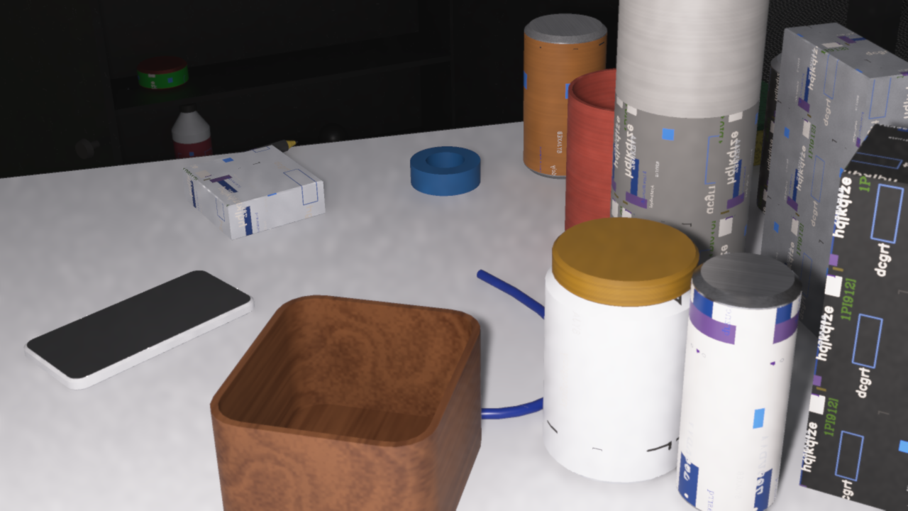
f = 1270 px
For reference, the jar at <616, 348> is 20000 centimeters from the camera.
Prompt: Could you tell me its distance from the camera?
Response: 20000 centimeters can't be right. It looks like about 64.7 centimeters.

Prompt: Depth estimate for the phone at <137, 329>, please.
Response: 83.2 centimeters

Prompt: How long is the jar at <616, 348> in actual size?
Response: 14.3 centimeters

